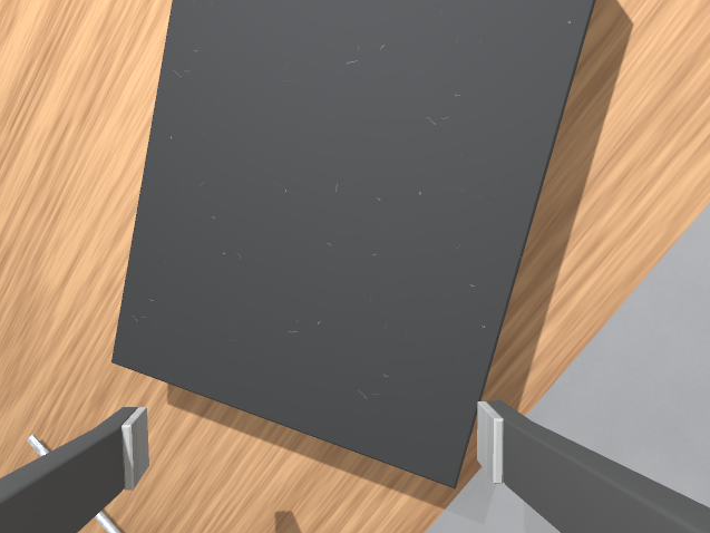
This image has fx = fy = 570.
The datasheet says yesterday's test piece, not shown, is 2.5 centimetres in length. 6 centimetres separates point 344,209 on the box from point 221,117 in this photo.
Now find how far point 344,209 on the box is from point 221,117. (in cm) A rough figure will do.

Straight line: 6 centimetres.

